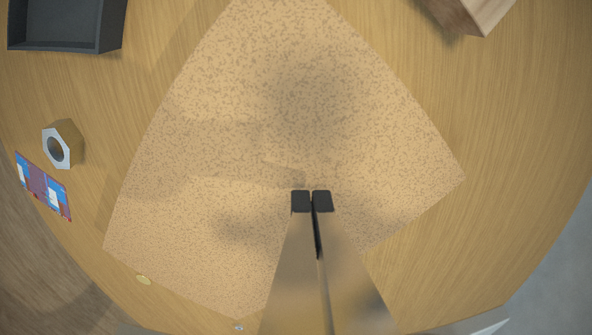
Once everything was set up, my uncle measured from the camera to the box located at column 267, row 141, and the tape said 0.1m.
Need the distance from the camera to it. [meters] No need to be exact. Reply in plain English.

The z-distance from the camera to the box located at column 267, row 141 is 0.1m.

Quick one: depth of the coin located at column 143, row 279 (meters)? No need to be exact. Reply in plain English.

The depth of the coin located at column 143, row 279 is 0.2m.

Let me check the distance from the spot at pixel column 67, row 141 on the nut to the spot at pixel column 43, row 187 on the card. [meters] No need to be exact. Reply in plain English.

A straight line from the spot at pixel column 67, row 141 on the nut to the spot at pixel column 43, row 187 on the card would be 0.1m long.

